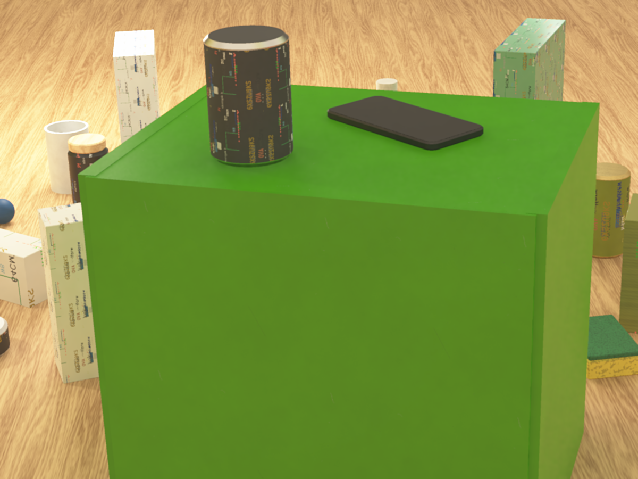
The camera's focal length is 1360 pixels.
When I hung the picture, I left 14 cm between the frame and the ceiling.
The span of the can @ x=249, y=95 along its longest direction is 12.5 cm.
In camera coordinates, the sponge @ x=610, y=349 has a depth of 158 cm.
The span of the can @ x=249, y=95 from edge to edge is 7.3 cm.
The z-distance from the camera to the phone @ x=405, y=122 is 126.4 cm.
